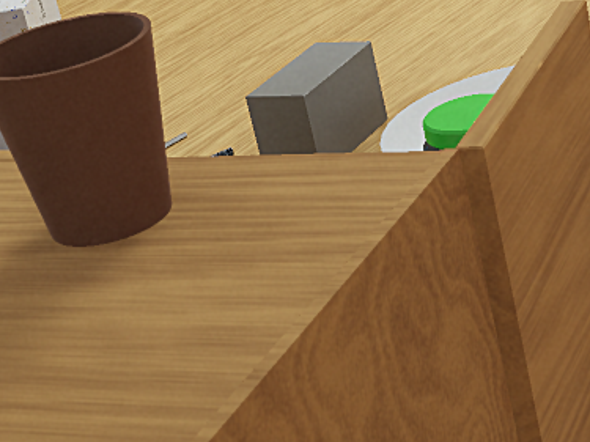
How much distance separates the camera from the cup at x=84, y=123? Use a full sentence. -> The scene depth at the cup at x=84, y=123 is 73.1 centimeters.
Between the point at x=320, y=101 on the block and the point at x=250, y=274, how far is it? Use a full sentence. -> The 3D distance between the point at x=320, y=101 on the block and the point at x=250, y=274 comes to 76.3 centimeters.
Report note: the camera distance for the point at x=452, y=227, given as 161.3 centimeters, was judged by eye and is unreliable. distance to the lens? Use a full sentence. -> Along the camera's viewing axis, the point at x=452, y=227 is 76.1 centimeters out.
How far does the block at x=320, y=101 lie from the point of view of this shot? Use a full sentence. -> The scene depth at the block at x=320, y=101 is 145.3 centimeters.
